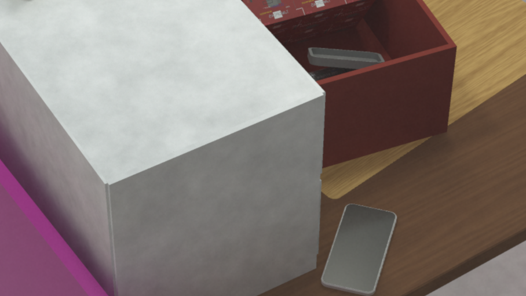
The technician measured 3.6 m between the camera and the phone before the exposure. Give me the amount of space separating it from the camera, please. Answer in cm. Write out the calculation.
Depth ≈ 360.0 cm (from the question)
So the depth is 360.0 cm.
